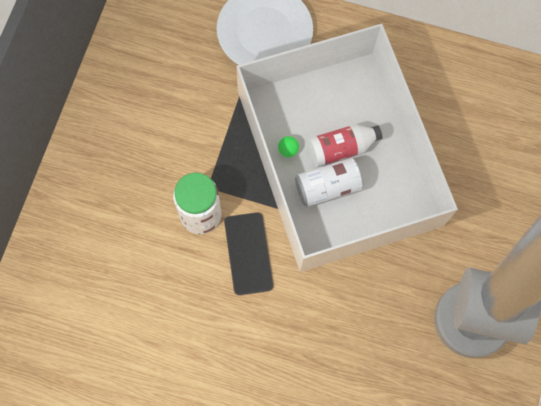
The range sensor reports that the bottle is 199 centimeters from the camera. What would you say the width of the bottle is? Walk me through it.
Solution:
Distance from the camera = 199.0 cm, as given
Endpoints: (341, 128), (350, 157)
Size in pixels = √((350 - 341)² + (157 - 128)²) = 30 px
Focal length ≈ 810 px
True size = distance from the camera × size in pixels / focal length = 199.0 × 30 / 810 = 7.4 cm
